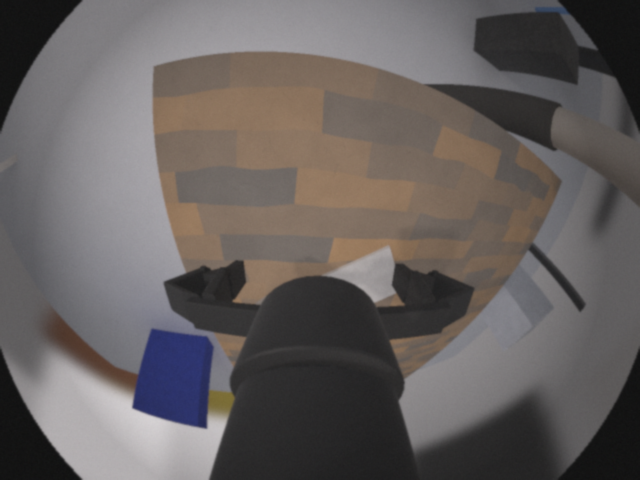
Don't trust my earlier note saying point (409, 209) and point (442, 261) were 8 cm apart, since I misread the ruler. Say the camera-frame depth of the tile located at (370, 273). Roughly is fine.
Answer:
28 cm
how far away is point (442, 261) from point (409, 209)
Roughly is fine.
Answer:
14 cm
